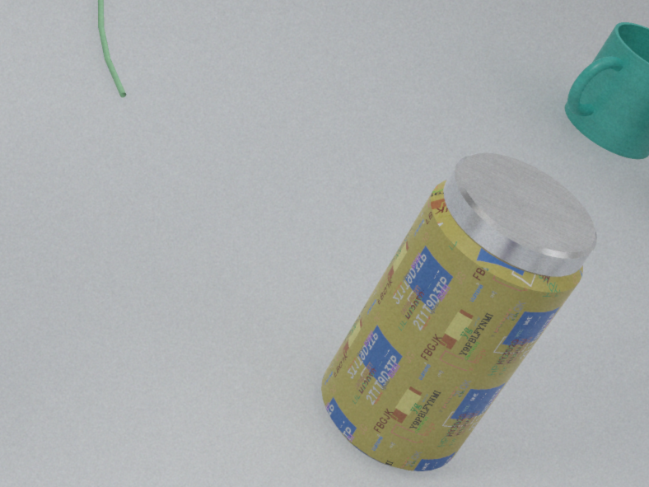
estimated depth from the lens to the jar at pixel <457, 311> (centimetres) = 57.5
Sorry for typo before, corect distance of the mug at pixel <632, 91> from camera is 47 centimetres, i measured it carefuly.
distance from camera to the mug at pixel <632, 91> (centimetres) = 47
